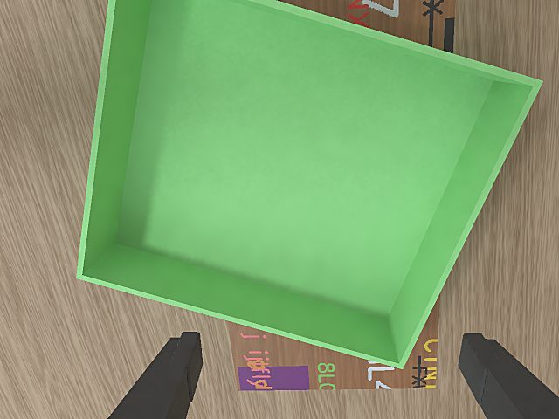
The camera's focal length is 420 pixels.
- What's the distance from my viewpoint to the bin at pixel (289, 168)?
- 357 mm
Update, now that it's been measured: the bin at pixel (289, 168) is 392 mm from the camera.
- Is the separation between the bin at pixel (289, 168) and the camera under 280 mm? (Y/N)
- N
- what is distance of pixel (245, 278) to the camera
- 436 mm
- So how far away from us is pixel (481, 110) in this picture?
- 359 mm
